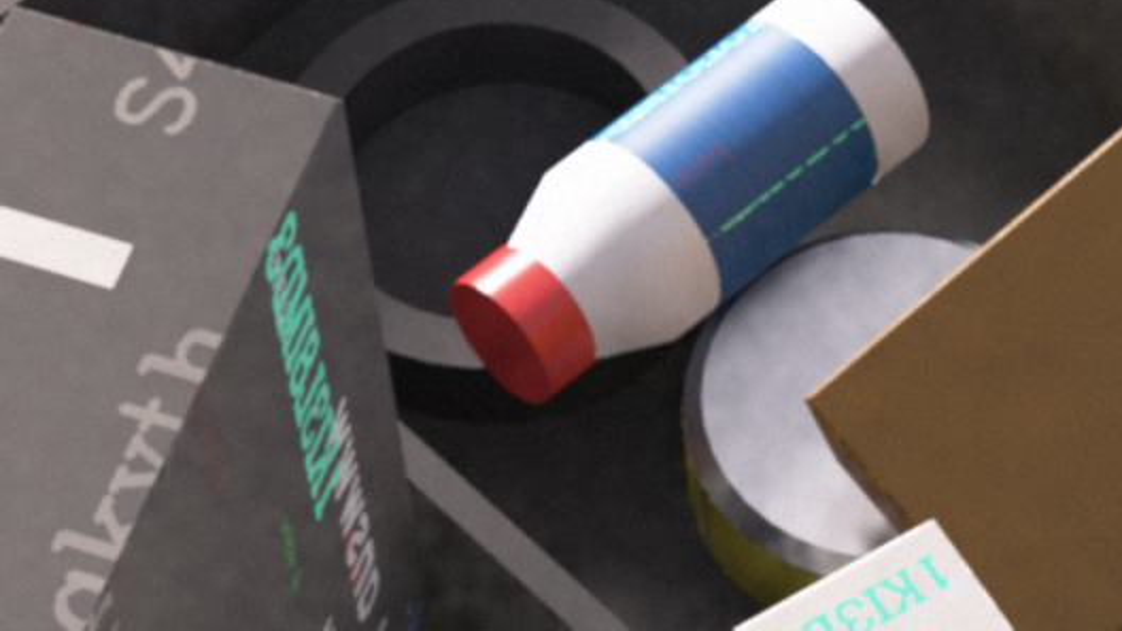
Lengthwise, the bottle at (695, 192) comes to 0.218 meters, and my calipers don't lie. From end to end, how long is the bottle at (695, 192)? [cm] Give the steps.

Physical size = 21.8 cm (as stated)
Answer: 21.8 cm
